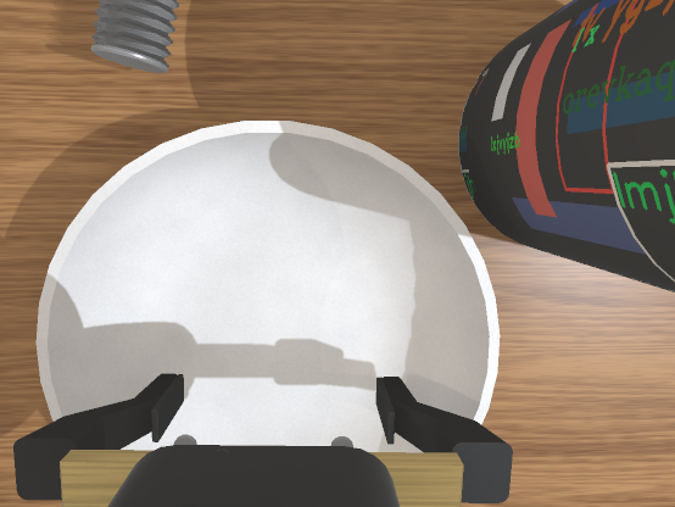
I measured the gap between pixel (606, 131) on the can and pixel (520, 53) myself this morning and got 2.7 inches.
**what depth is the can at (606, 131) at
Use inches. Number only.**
4.1

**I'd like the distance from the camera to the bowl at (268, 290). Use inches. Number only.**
8.2

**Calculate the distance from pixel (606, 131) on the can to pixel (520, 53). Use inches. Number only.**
2.7

